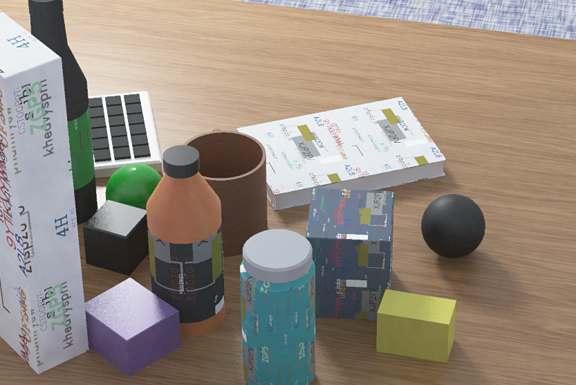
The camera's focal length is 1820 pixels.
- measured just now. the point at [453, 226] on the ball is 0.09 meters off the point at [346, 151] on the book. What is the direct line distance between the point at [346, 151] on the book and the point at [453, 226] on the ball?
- 0.09 meters
